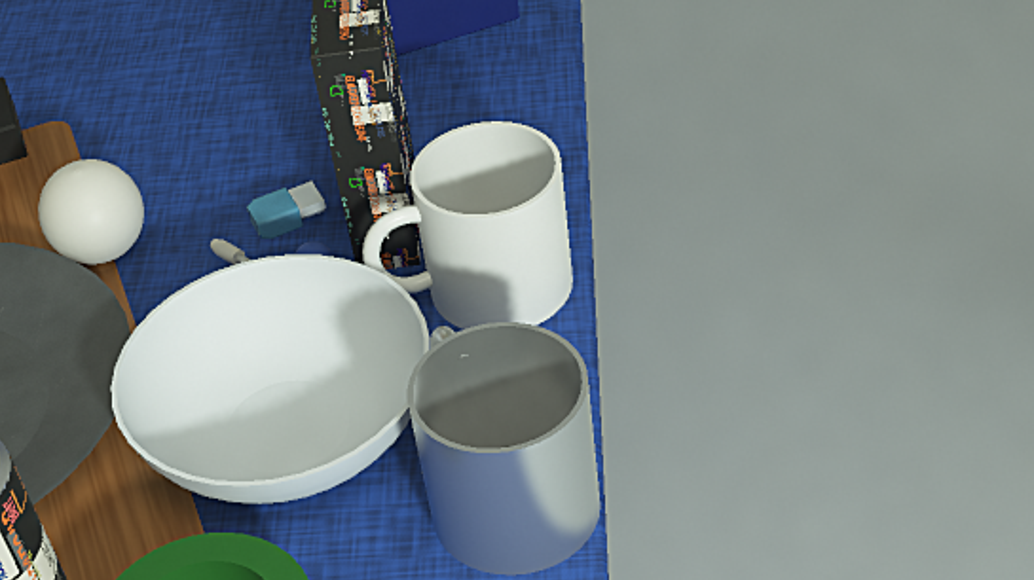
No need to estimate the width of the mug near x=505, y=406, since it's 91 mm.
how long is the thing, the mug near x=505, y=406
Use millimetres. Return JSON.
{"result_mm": 136}
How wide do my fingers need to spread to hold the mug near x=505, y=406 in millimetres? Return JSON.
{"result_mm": 91}
